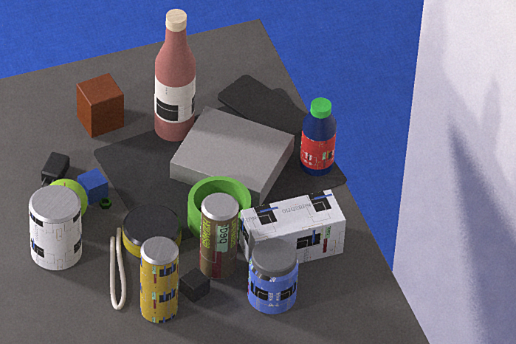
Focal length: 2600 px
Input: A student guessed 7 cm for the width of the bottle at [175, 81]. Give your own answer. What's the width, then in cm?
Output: roughly 6 cm
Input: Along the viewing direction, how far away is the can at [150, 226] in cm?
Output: roughly 377 cm
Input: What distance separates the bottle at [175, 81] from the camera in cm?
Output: roughly 383 cm
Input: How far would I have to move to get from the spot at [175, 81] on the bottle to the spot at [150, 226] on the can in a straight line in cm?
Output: roughly 23 cm
